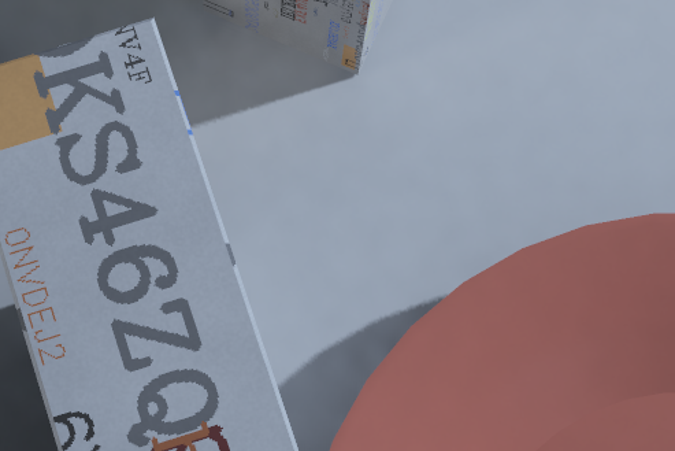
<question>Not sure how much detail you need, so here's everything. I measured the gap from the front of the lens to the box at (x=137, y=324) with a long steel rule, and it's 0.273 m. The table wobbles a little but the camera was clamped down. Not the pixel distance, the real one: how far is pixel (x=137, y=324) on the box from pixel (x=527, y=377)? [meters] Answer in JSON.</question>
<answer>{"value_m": 0.158}</answer>
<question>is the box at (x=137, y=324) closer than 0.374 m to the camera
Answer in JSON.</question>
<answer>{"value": true}</answer>
